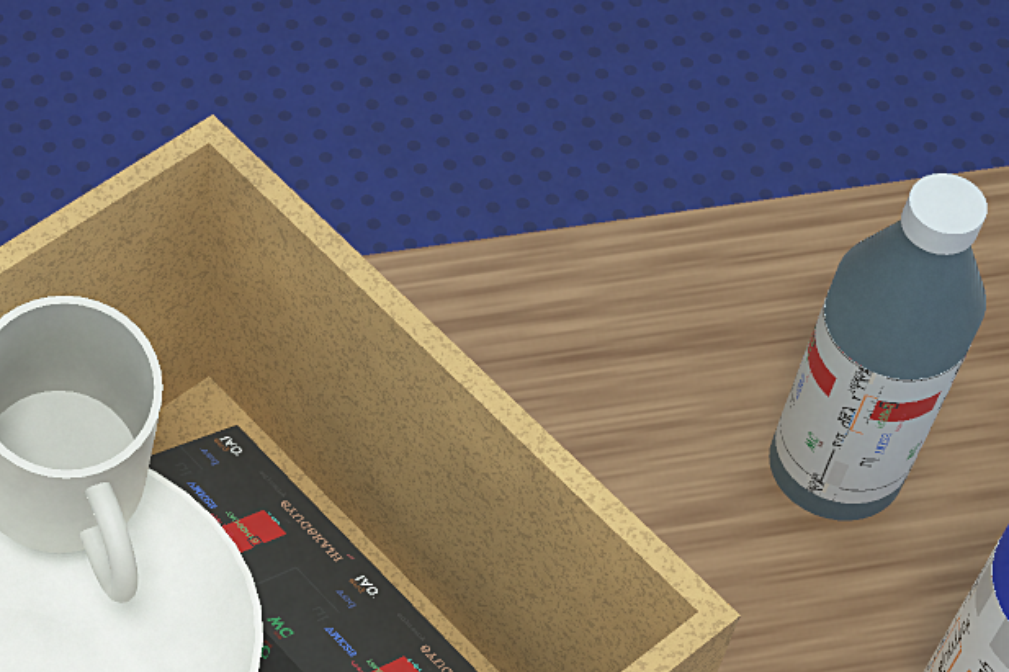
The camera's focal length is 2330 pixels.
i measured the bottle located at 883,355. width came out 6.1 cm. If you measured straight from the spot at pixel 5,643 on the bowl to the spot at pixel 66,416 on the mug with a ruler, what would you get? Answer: 9.5 cm
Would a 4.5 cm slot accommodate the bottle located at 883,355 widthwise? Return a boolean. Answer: False
